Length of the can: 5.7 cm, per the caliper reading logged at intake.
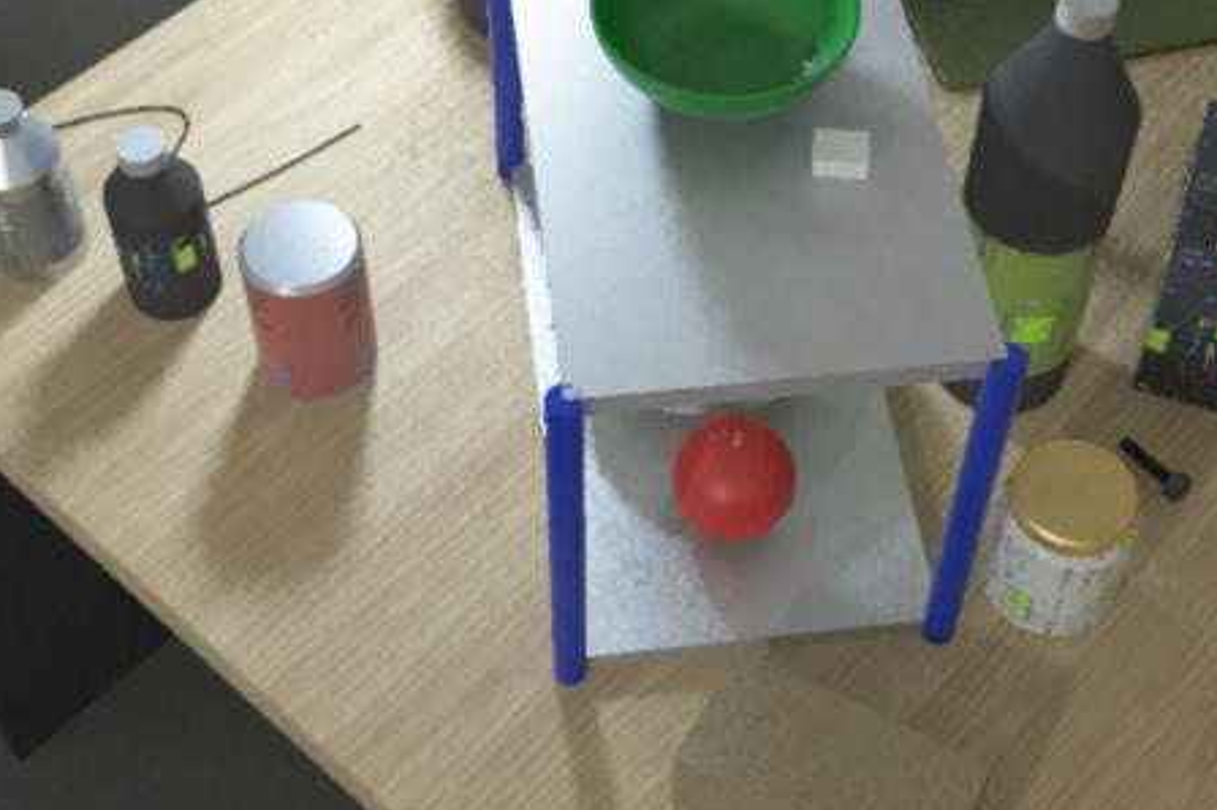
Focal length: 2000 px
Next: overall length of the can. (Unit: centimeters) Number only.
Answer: 5.7
